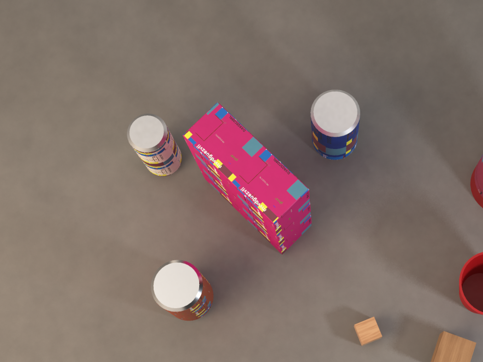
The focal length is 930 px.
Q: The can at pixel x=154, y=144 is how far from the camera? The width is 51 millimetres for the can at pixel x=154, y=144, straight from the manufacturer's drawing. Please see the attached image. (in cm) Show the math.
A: Physical span: about 5.1 cm (given)
Endpoints: (139, 155), (171, 134)
Span in pixels = sqrt((171 - 139)^2 + (155 - 134)^2) = 38 px
Distance from the camera = focal length * physical span / span in pixels = 930 * 5.1 / 38 = 124.8 cm
